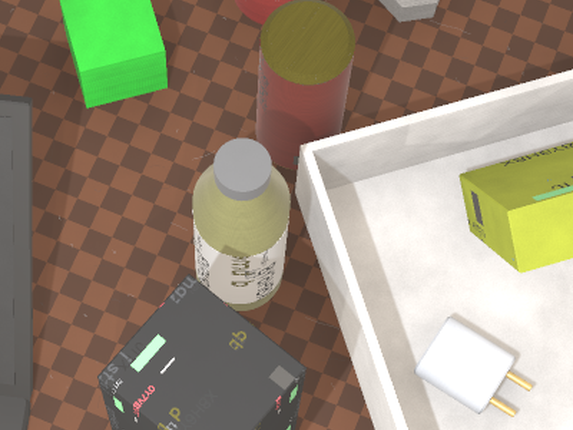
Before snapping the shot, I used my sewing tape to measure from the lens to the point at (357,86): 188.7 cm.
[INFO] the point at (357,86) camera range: 188.7 cm
